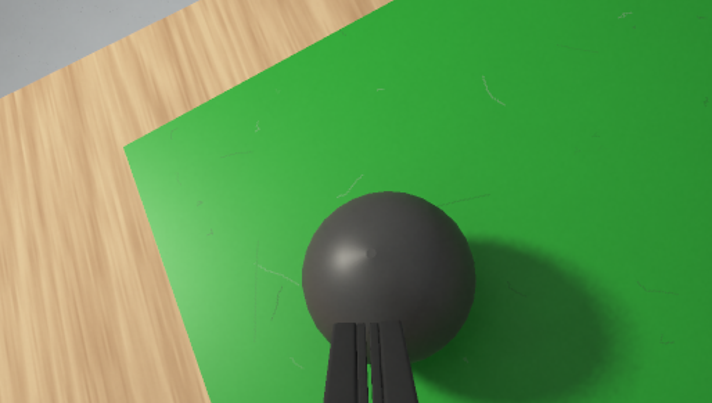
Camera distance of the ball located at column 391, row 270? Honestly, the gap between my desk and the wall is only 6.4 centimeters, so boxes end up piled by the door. 18.1 centimeters
